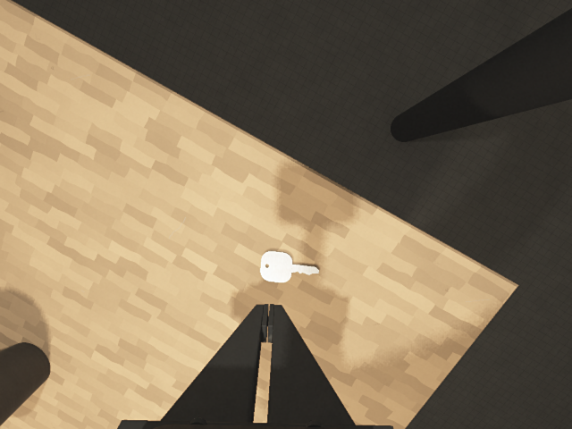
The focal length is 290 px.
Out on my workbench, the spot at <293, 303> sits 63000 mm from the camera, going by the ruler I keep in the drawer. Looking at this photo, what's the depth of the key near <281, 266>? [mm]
258 mm

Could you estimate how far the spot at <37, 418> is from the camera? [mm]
322 mm

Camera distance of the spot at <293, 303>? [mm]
63000 mm can't be right. It looks like about 266 mm.

